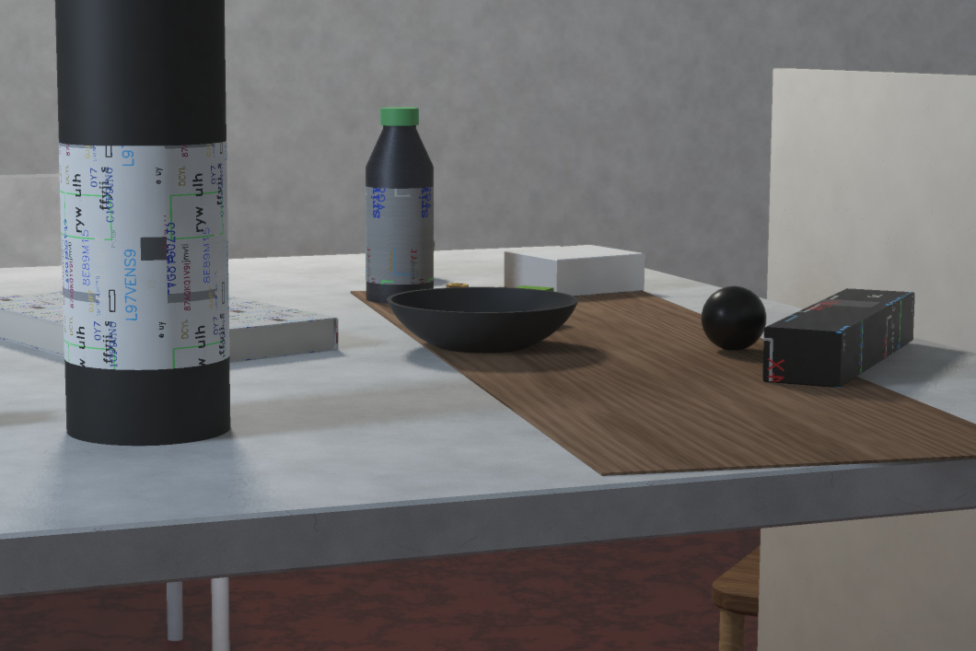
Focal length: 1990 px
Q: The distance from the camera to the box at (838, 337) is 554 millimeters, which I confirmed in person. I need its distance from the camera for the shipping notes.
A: 554 millimeters
